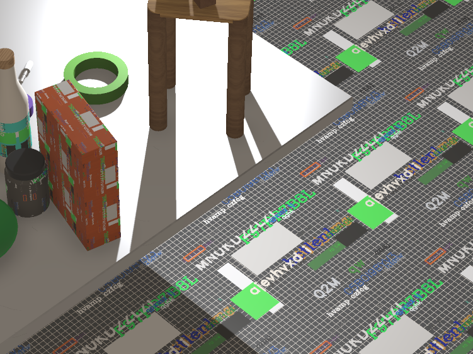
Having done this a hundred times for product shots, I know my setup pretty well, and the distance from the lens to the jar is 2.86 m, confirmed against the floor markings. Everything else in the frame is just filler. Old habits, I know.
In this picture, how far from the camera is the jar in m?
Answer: 2.86 m
